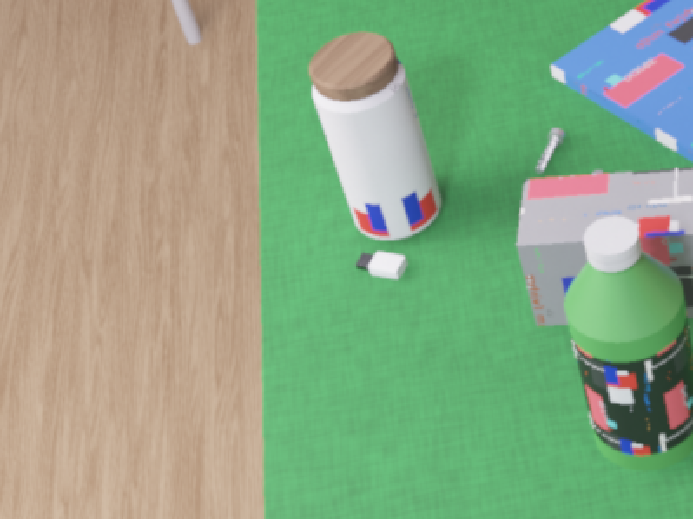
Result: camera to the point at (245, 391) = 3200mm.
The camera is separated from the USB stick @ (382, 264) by 1556mm.
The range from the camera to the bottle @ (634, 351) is 1245mm.
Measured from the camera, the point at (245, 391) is 3200mm away.
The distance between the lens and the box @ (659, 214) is 1392mm.
